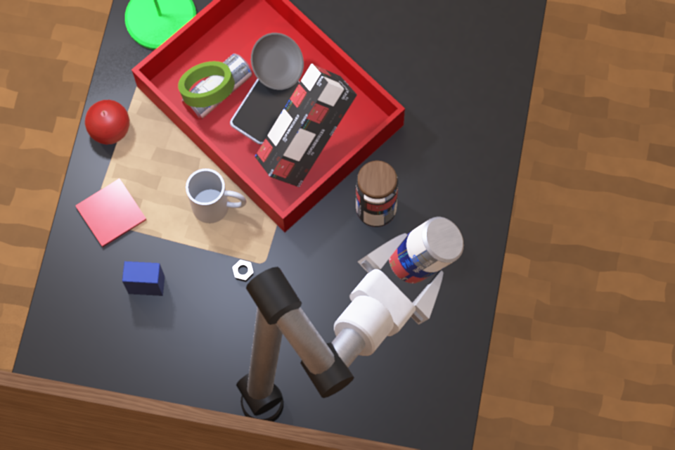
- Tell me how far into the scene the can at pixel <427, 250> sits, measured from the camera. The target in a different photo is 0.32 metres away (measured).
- 2.3 metres
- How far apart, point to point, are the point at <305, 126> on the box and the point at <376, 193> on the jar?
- 0.18 metres
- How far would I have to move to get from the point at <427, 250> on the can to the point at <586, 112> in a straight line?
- 1.58 metres
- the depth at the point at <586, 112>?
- 3.77 metres
